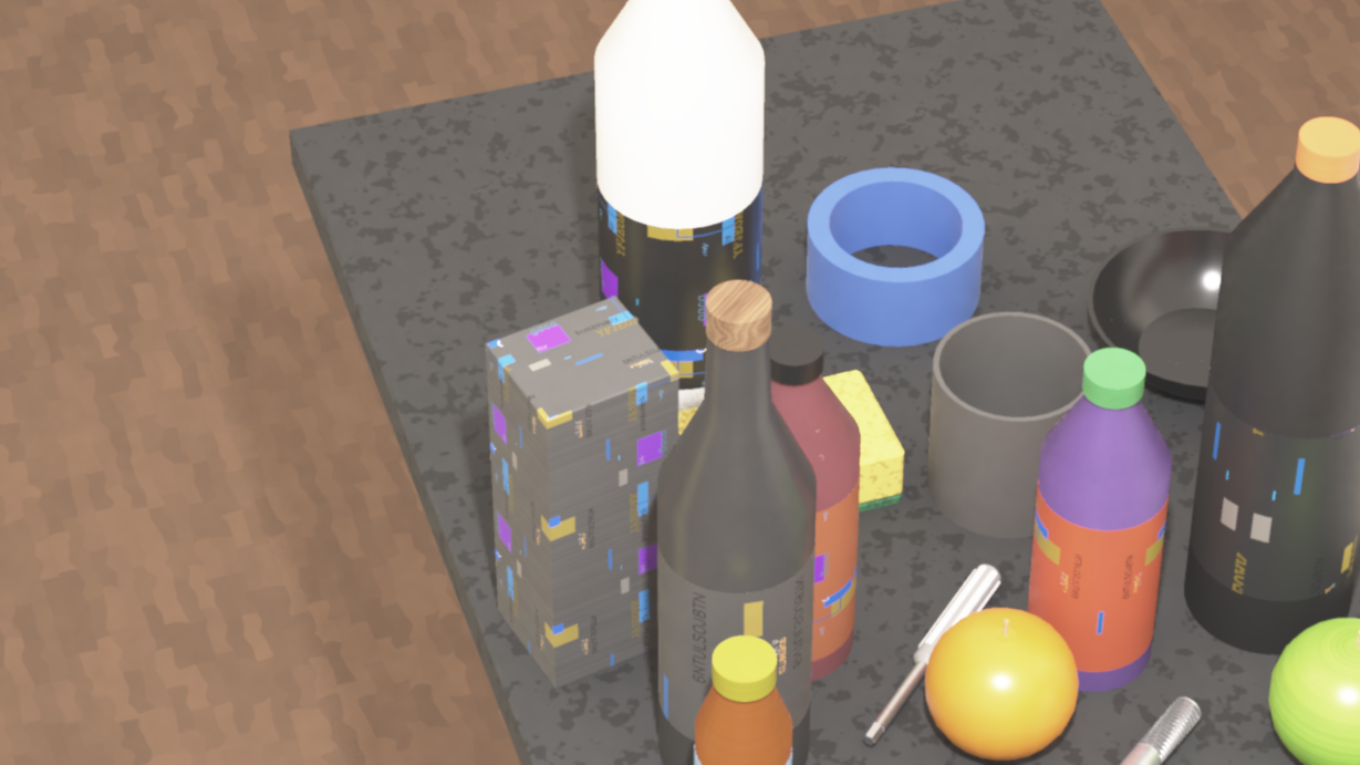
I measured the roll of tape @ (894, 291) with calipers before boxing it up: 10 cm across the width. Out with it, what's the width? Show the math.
True size = 10.0 cm (as stated)
Answer: 10.0 cm
